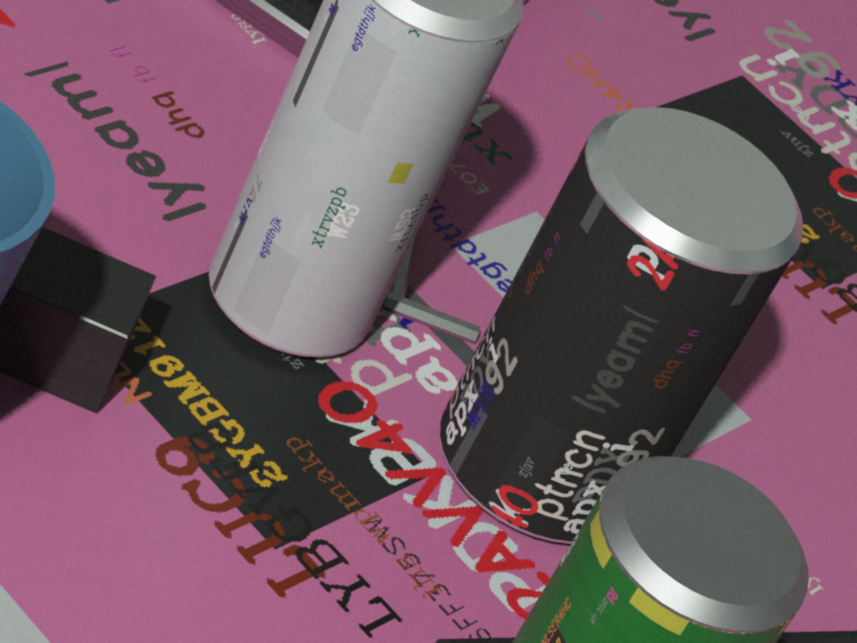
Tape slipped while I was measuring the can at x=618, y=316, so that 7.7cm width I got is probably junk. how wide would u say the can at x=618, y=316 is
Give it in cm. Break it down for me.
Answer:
Distance ≈ 77.9 cm
Endpoints: (516, 273), (717, 380)
Size in pixels = √((717 − 516)² + (380 − 273)²) = 228 px
Focal length ≈ 2730 px
Real size = distance × size in pixels / focal length = 77.9 × 228 / 2730 = 6.5 cm
